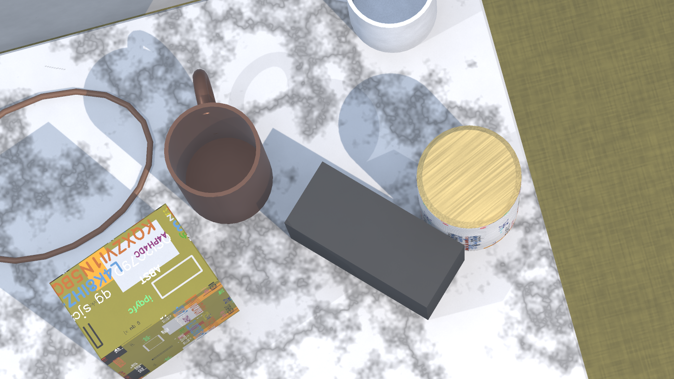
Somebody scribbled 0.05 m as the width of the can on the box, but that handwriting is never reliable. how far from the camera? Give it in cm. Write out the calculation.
Physical span: about 7.2 cm
Edges: (417, 188), (520, 188)
Span in the image = 520 - 417 = 103 px
Focal length: about 2460 px
Depth = focal length * physical span / span in the image = 2460 * 7.2 / 103 = 172.0 cm
